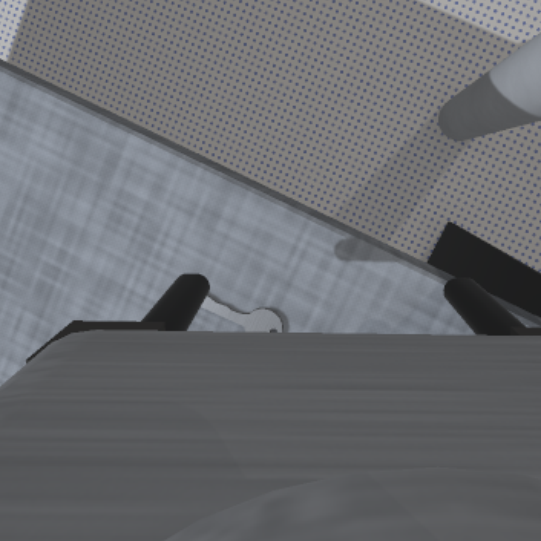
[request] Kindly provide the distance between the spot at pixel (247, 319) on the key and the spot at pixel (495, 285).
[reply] 16.8 inches.
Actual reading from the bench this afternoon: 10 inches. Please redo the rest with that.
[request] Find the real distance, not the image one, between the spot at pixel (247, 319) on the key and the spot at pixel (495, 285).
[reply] 10 inches.
